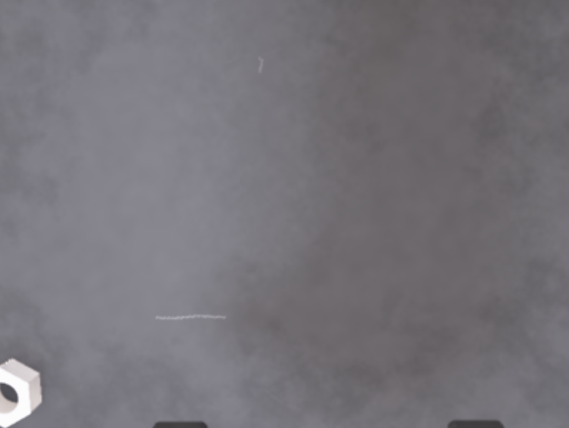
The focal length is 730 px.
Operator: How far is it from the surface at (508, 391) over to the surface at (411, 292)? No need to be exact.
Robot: approximately 4 cm
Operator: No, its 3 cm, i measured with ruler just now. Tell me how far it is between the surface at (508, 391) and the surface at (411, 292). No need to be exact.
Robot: 3 cm
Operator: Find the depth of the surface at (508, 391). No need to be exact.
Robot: approximately 15 cm
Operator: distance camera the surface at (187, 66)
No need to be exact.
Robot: approximately 15 cm
